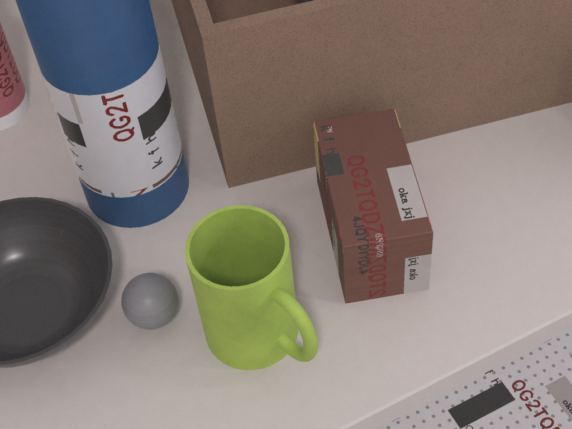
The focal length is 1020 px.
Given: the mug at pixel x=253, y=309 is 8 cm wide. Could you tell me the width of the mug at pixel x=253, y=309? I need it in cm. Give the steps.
True span ≈ 8.0 cm (given)
Answer: 8.0 cm
